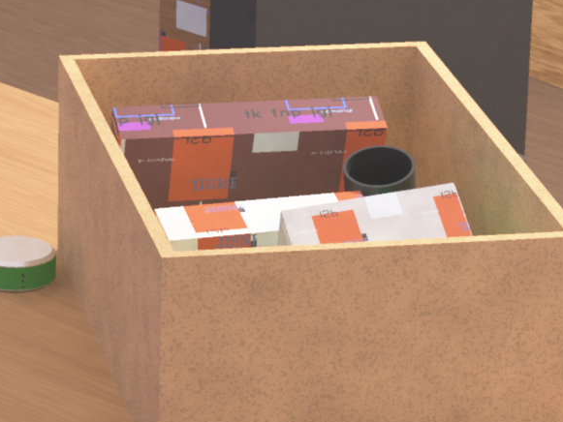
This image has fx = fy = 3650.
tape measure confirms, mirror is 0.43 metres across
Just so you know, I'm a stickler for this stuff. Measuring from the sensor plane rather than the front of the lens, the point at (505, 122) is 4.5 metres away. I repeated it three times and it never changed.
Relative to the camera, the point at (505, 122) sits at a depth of 4.5 metres.
